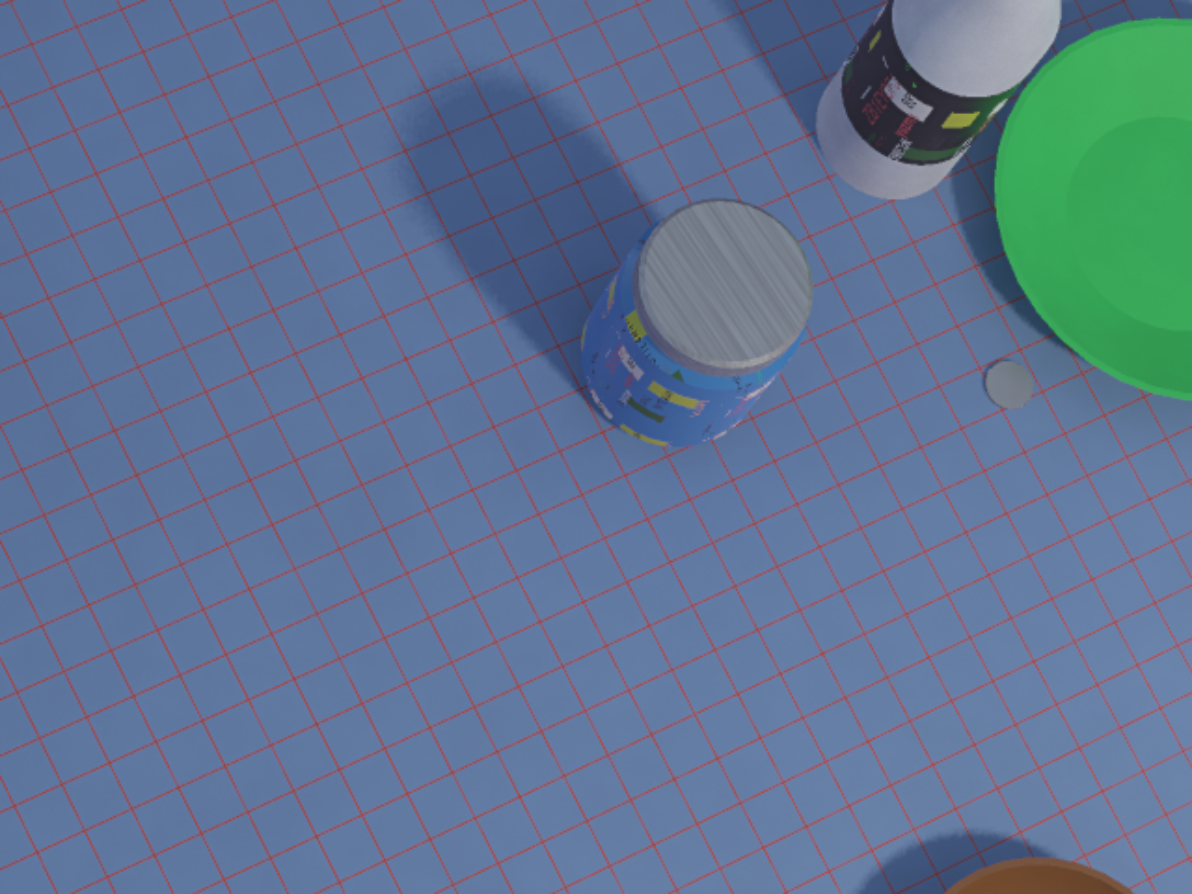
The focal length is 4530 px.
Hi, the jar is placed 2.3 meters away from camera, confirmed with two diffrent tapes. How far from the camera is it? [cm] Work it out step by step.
Distance = 230.0 cm (as stated)
No estimate is needed, so the answer is 230.0 cm.
